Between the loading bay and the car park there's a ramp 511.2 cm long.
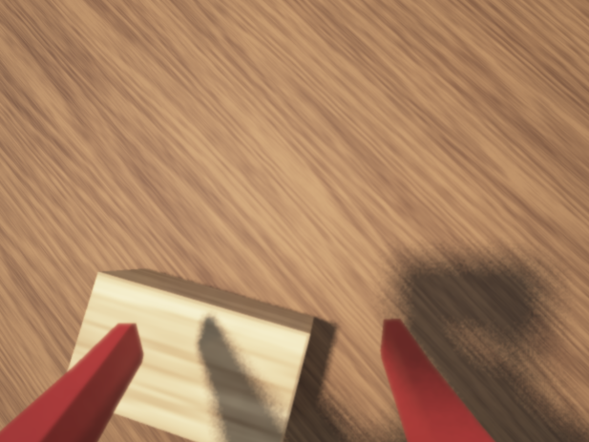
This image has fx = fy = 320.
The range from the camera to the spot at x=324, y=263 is 13.3 cm.
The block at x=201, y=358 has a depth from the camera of 10.4 cm.
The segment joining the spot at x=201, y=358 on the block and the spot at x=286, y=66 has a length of 12.5 cm.
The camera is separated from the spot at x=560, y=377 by 11.9 cm.
